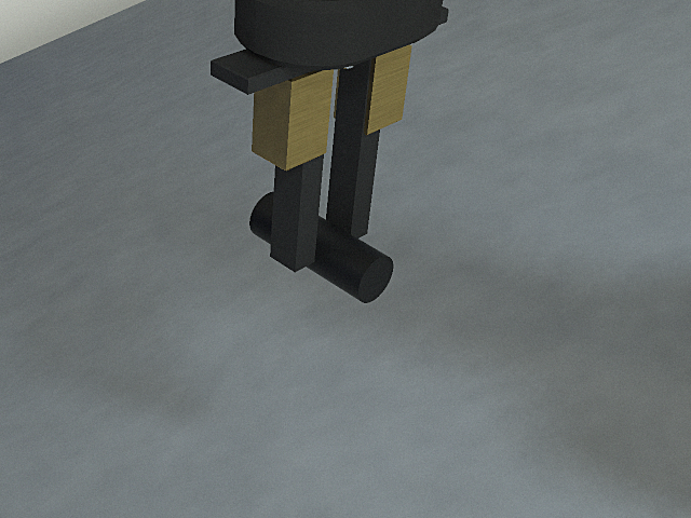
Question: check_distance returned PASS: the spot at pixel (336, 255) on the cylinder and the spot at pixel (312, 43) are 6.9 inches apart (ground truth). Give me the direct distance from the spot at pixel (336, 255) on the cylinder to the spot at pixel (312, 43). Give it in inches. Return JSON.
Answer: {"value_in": 6.9}

